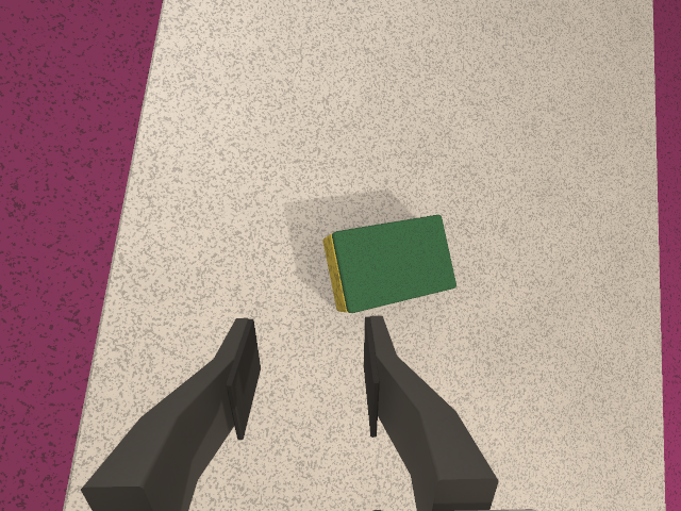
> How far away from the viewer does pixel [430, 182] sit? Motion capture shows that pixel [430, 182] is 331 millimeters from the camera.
331 millimeters.
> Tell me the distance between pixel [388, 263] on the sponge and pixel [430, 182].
104 millimeters.
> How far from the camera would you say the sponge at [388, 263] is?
273 millimeters.
